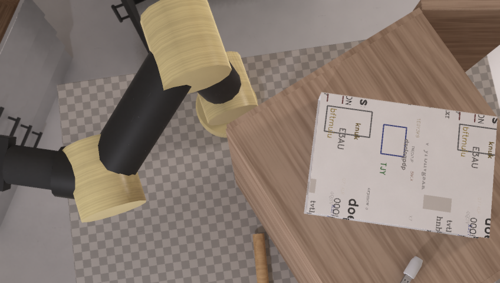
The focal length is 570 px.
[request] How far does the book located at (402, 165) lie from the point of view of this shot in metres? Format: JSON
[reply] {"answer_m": 0.631}
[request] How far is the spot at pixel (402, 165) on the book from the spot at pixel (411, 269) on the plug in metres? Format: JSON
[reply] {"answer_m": 0.115}
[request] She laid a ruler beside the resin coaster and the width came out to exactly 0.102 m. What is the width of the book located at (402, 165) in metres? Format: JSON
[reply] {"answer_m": 0.137}
